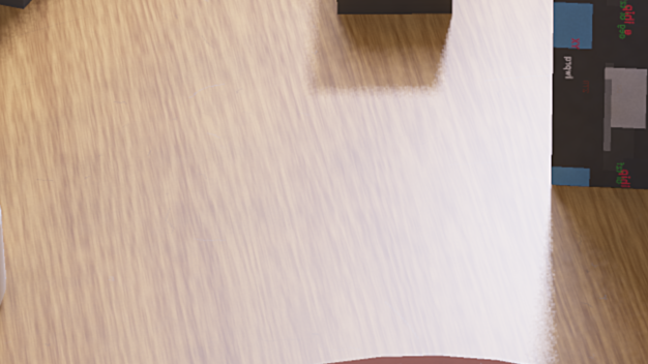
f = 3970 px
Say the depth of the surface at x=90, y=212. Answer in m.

1.39

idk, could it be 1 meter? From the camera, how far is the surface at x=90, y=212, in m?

1.39

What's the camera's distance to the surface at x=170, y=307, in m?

1.34

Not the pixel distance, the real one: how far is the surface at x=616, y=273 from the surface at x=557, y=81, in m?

0.07

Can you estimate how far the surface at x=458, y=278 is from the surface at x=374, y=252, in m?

0.03

